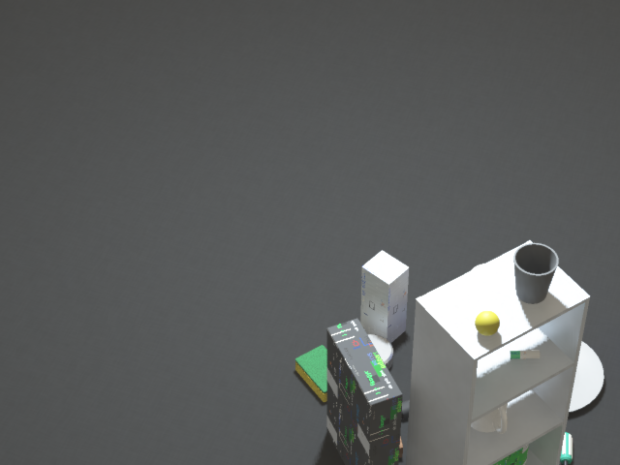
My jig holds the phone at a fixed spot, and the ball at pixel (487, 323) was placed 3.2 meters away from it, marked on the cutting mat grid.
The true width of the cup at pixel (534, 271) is 0.08 meters.
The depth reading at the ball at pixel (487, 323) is 3.2 meters.
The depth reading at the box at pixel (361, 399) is 3.5 meters.
